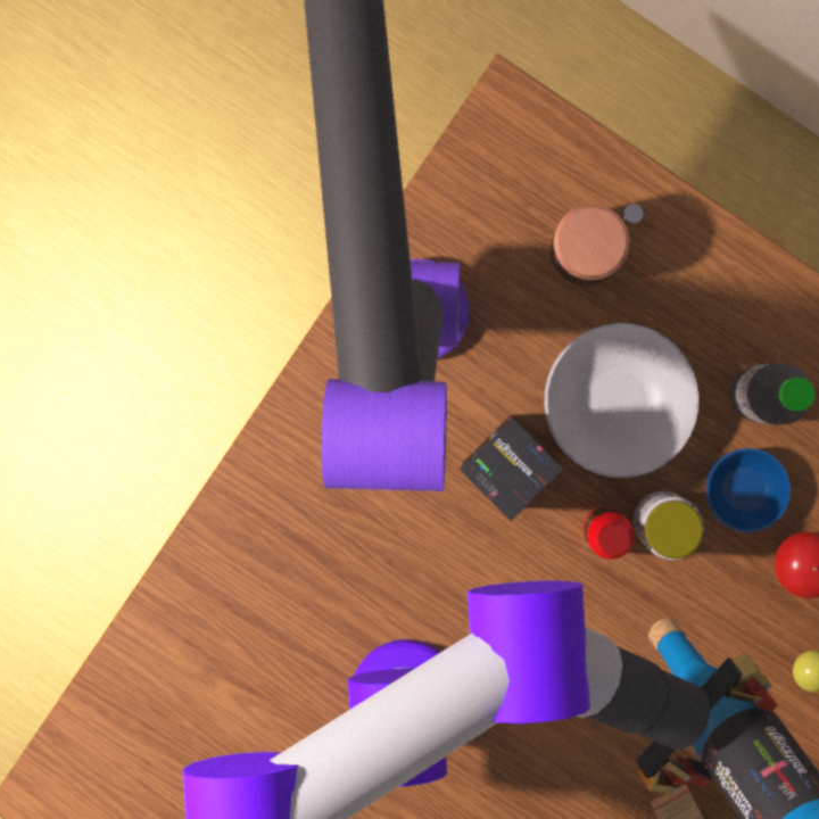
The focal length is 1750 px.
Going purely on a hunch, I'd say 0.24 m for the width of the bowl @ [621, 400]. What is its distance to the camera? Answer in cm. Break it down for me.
Actual span ≈ 15.5 cm
Opposite edges: (545, 400), (697, 400)
Apparent span = 697 - 545 = 152 px
Depth = focal length · actual span / apparent span = 1750 · 15.5 / 152 = 178.5 cm
